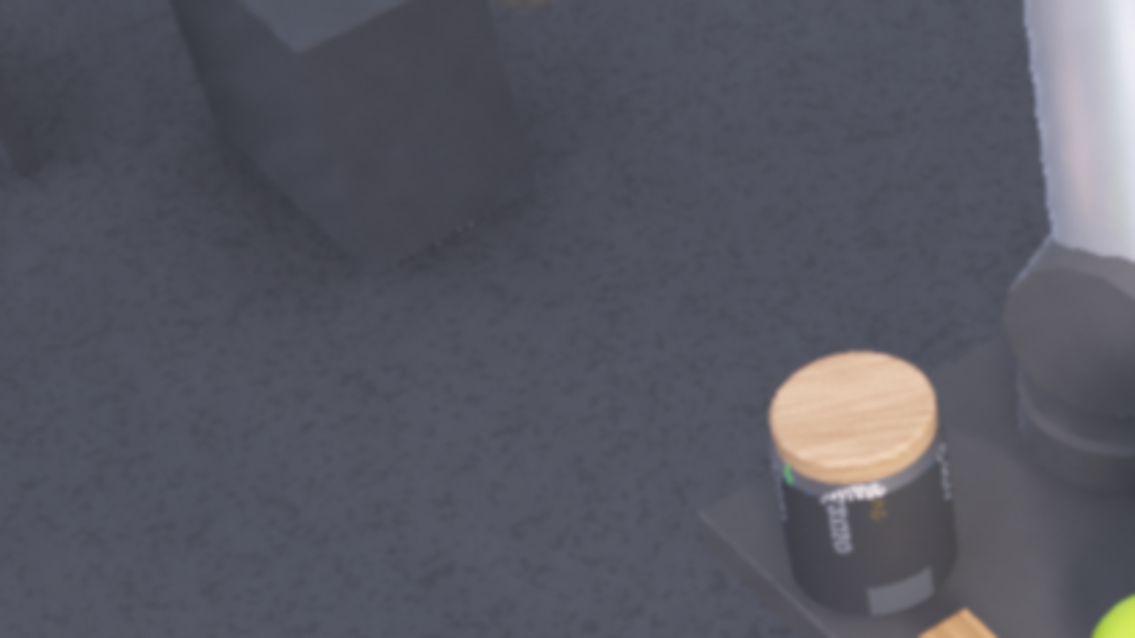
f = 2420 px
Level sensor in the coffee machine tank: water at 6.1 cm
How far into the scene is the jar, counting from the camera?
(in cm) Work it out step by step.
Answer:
Physical size ≈ 13.1 cm
Opposite edges: (846, 354), (878, 614)
Size in pixels = √((878 - 846)² + (614 - 354)²) = 262 px
Distance from the camera = focal length × physical size / size in pixels = 2420 × 13.1 / 262 = 121.0 cm
